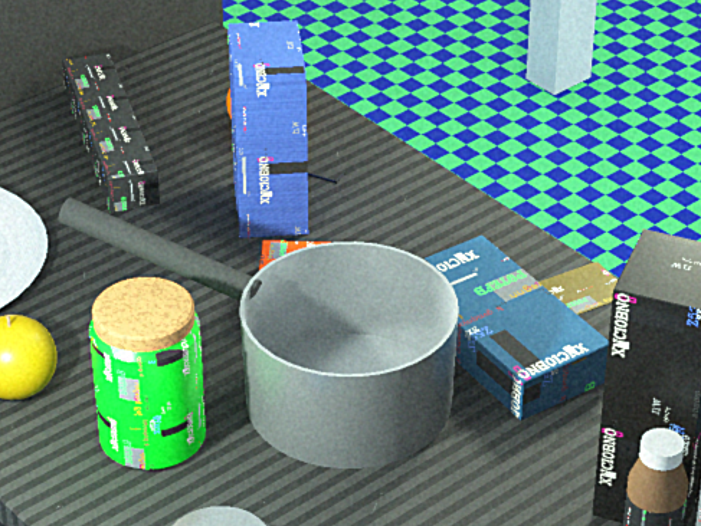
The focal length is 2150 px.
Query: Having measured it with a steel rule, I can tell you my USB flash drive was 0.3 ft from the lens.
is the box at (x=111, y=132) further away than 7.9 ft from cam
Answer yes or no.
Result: no
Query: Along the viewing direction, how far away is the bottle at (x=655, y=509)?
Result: Looks like 5 ft.
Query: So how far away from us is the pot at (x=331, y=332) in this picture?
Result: I'd estimate 5.9 ft.
